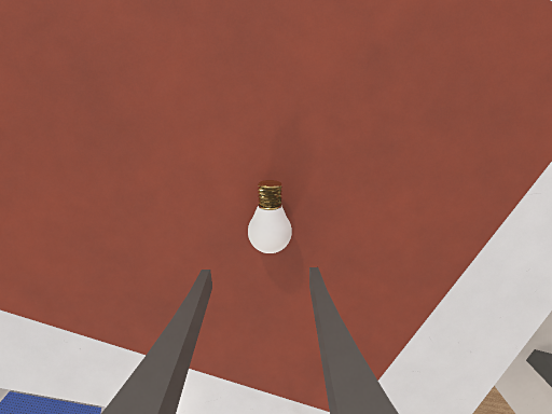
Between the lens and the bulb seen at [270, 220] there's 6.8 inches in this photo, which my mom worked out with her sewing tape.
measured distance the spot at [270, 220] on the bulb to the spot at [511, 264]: 7 inches.
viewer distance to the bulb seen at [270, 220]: 6.8 inches.
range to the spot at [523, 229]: 8.1 inches.
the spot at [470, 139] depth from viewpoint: 7.2 inches.
